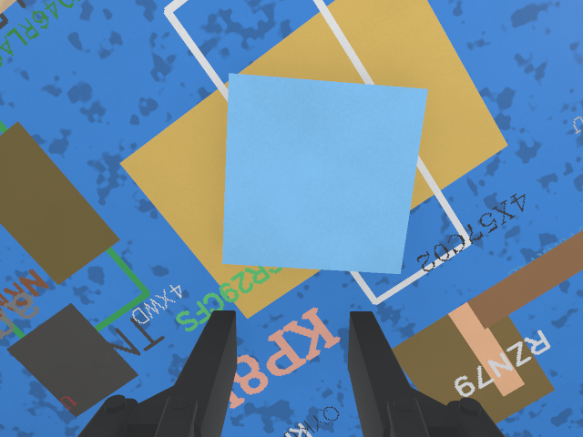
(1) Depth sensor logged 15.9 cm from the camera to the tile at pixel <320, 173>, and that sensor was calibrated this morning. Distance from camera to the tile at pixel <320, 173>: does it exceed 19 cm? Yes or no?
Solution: No.
